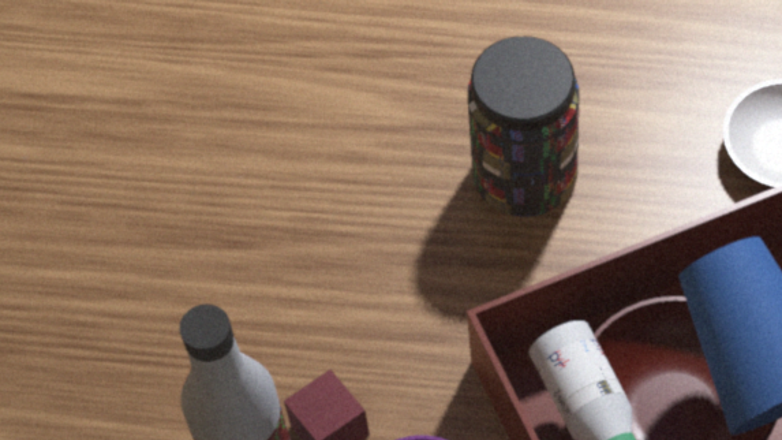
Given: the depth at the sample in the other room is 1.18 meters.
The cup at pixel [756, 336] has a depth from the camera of 1.28 meters.
